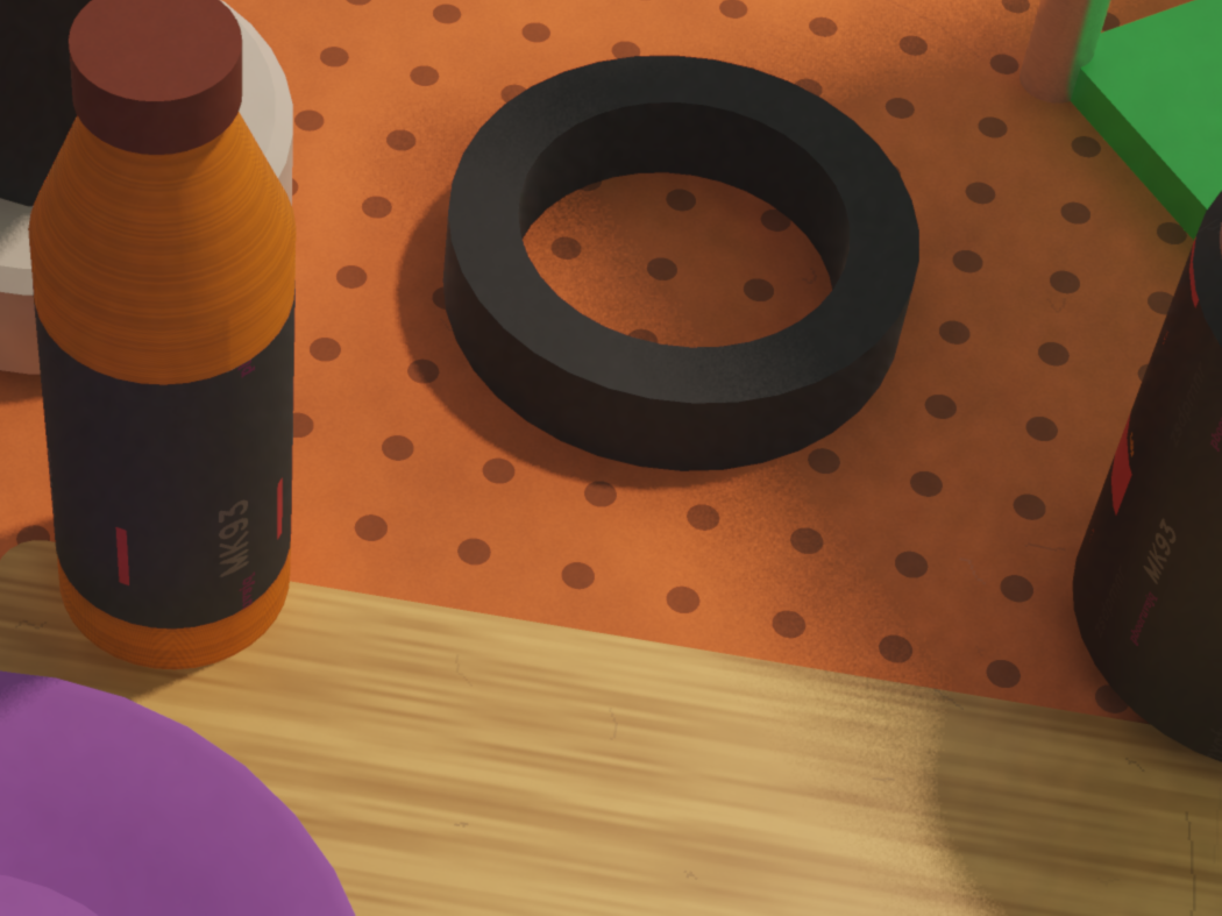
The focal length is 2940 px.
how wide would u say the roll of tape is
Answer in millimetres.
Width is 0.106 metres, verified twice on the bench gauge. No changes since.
106 mm

